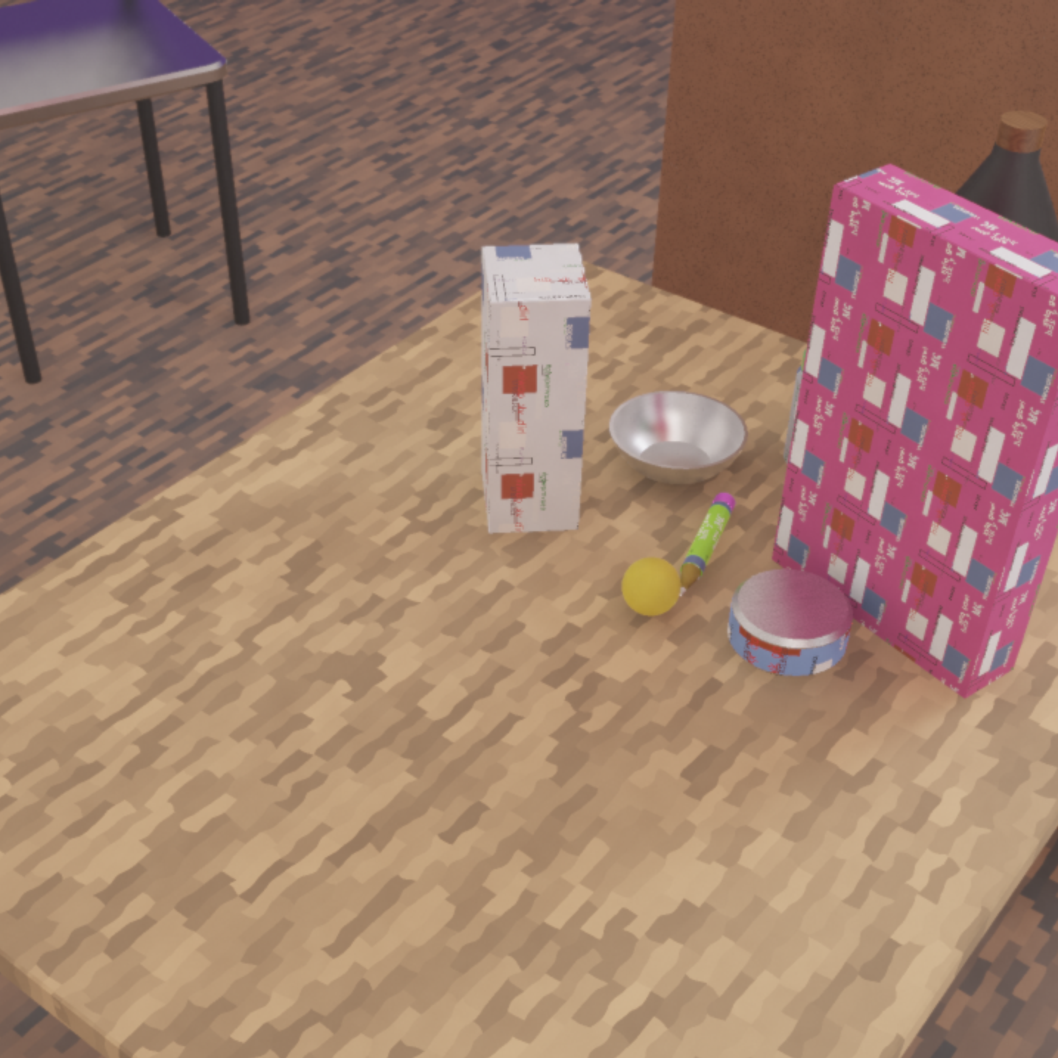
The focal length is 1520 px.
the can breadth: 8 cm
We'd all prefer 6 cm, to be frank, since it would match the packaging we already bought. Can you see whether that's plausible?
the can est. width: 8 cm
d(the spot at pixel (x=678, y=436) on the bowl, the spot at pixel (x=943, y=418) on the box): 34 cm
